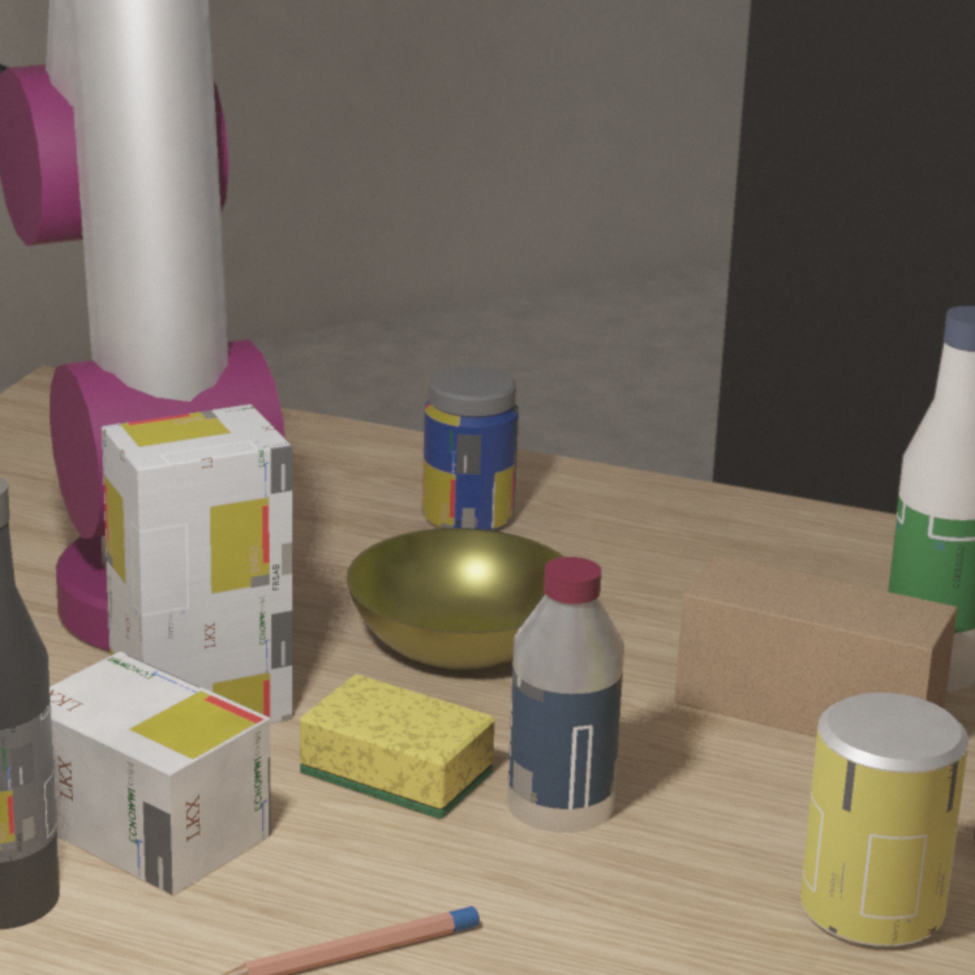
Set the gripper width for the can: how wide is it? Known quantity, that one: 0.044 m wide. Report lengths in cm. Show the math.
True span ≈ 4.4 cm (from the question)
So the width is 4.4 cm.
